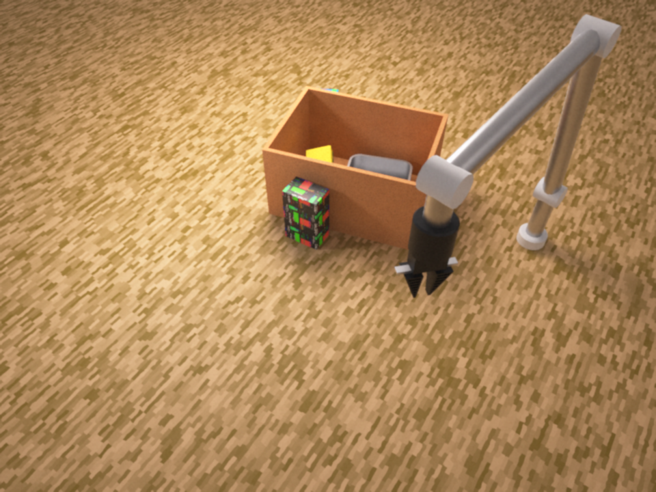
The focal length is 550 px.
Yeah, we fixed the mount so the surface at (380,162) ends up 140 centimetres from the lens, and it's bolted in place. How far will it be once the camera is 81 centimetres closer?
It works out to 59 centimetres.
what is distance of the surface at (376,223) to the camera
It's 123.2 centimetres away.
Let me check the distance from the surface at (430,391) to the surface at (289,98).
Straight line: 101.3 centimetres.
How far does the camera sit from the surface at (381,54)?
That's 184.2 centimetres.
